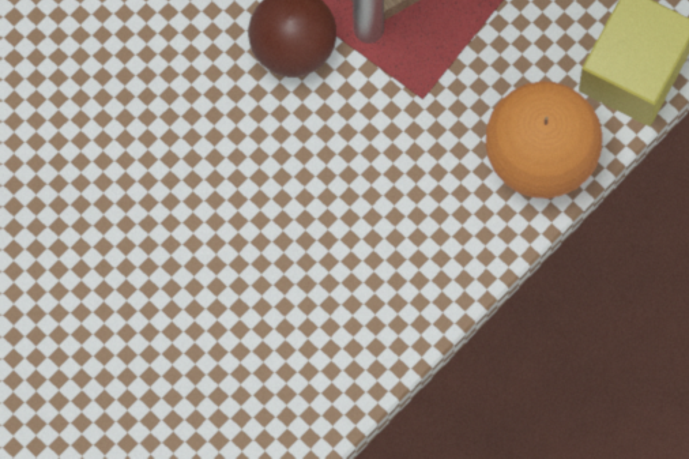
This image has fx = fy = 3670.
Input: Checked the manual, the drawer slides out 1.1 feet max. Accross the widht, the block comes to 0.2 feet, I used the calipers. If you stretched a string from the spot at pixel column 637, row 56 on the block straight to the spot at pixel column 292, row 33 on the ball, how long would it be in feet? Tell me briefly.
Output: Straight line: 0.8 feet.
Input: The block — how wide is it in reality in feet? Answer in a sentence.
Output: I'll go with the given 0.2 feet.
